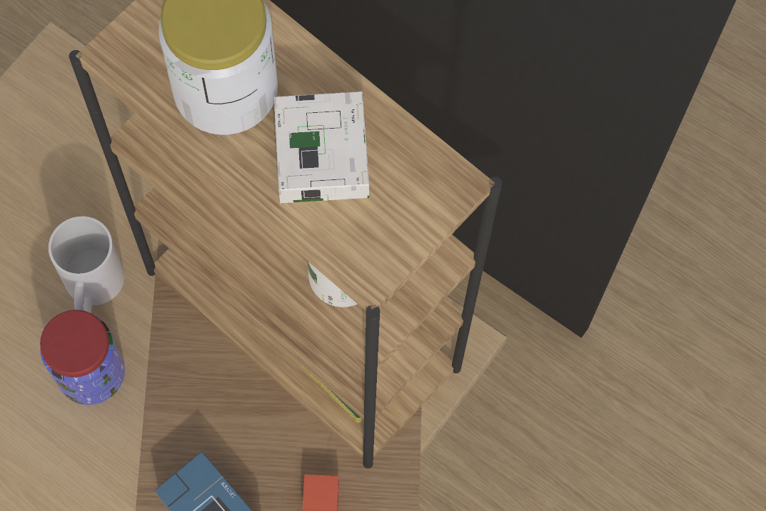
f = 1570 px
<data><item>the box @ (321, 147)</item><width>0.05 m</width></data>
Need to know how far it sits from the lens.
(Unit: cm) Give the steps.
Physical span = 5.0 cm, as given
Opposite edges: (277, 150), (366, 144)
Apparent span = sqrt((366 - 277)^2 + (150 - 144)^2) = 89 px
Distance from the camera = focal length * physical span / apparent span = 1570 * 5.0 / 89 = 88.2 cm
